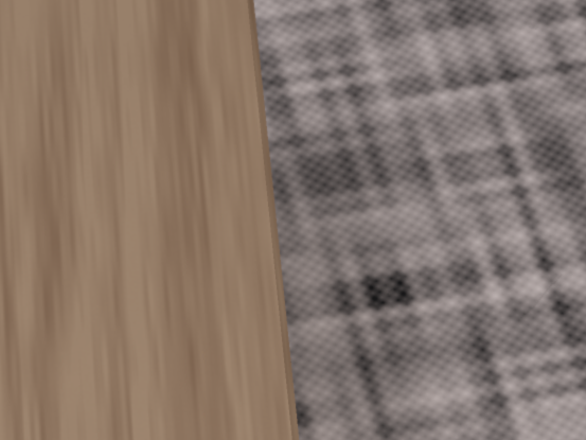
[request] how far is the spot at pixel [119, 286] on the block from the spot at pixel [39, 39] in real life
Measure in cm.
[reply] 6.3cm
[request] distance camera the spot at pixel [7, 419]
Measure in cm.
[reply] 72.1cm
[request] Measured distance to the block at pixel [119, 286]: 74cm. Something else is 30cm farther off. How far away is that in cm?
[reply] 104cm
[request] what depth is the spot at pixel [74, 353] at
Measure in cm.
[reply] 73cm
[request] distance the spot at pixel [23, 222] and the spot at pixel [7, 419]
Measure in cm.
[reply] 4.5cm
